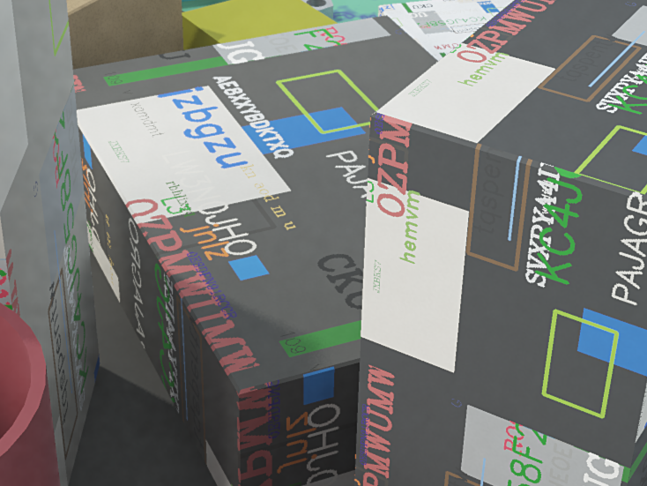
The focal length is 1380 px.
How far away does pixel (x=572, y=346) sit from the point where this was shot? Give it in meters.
0.263
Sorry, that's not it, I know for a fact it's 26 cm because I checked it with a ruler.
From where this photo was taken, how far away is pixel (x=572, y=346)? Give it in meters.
0.26
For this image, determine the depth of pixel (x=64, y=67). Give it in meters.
0.389
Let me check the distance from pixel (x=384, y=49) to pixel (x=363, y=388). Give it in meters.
0.27
